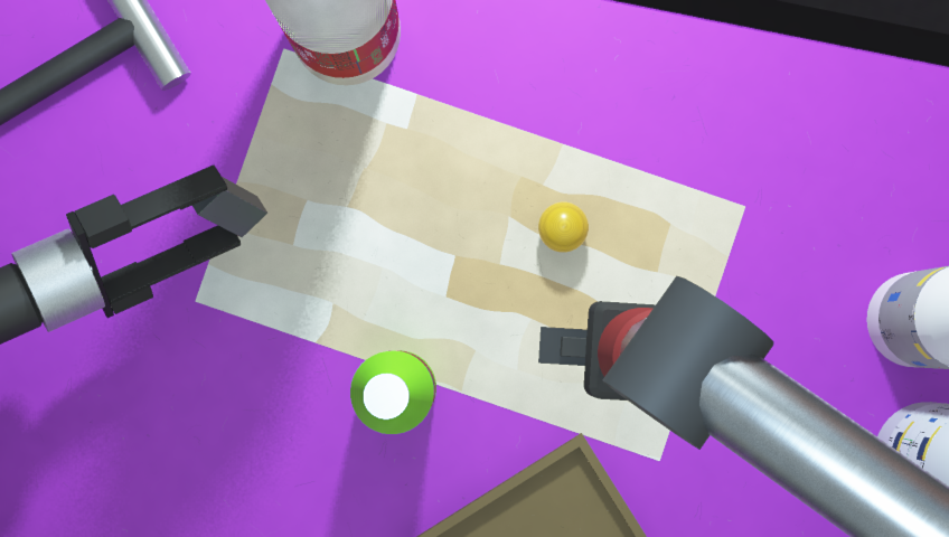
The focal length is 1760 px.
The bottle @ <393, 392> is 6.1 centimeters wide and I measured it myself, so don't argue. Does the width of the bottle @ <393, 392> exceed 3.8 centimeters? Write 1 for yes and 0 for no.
1
